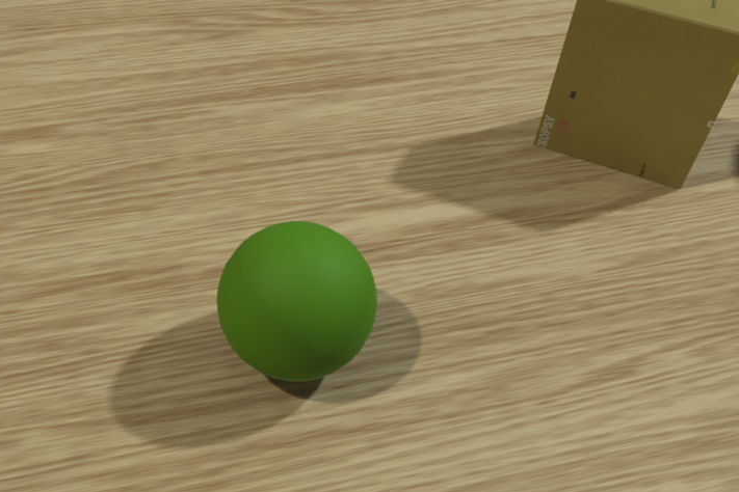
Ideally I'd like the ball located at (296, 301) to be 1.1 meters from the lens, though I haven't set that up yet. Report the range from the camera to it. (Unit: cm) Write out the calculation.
Actual size ≈ 5.4 cm
Edges: (226, 336), (368, 265)
Size in pixels = √((368 - 226)² + (336 - 265)²) = 159 px
Focal length ≈ 830 px
Depth = focal length × actual size / size in pixels = 830 × 5.4 / 159 = 28.2 cm
